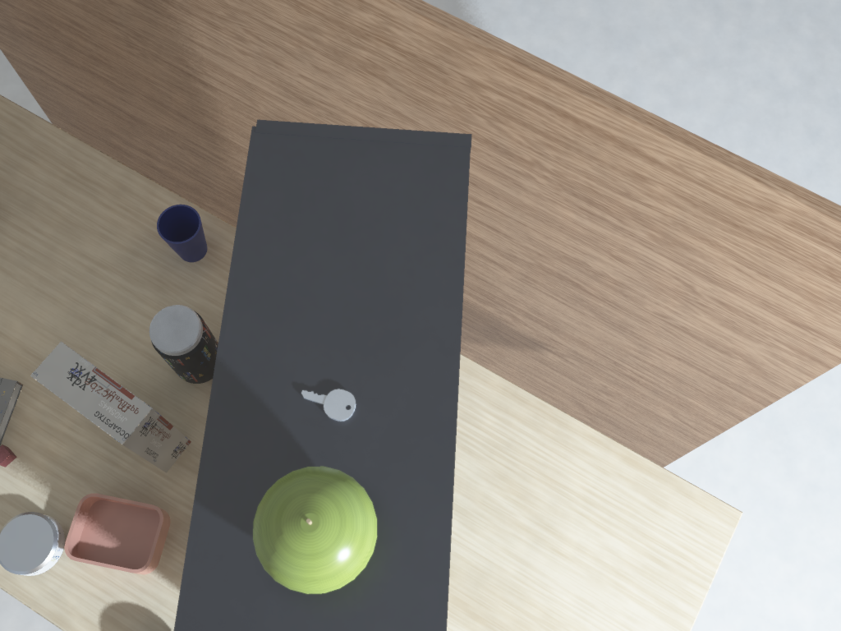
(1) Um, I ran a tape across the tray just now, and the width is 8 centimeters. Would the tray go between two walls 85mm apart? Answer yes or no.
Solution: yes
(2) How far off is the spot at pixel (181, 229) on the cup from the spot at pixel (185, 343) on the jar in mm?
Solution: 223
